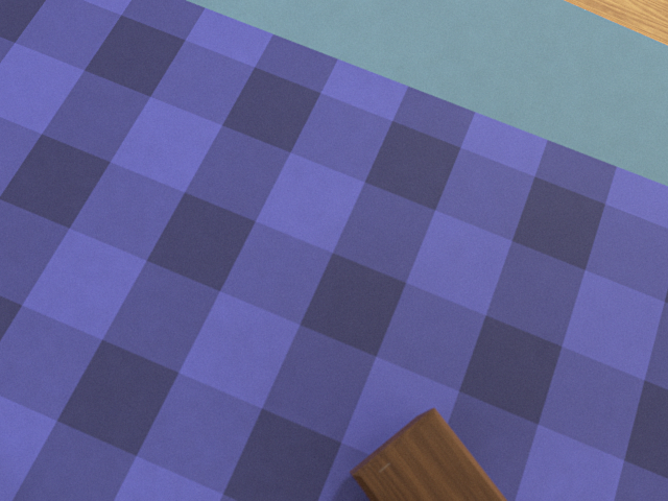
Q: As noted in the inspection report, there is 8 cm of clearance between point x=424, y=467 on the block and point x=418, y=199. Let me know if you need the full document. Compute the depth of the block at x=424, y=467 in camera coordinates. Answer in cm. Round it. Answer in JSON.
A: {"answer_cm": 13}
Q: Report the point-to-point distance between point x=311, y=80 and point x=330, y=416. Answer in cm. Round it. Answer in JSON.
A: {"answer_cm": 10}
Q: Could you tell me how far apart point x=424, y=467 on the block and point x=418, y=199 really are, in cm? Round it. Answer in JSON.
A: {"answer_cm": 8}
